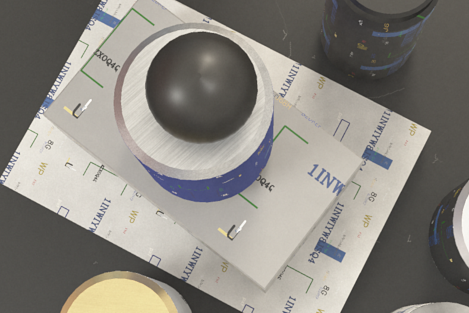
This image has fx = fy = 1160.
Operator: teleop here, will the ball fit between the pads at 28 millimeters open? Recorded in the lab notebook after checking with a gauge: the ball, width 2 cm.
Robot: Yes.
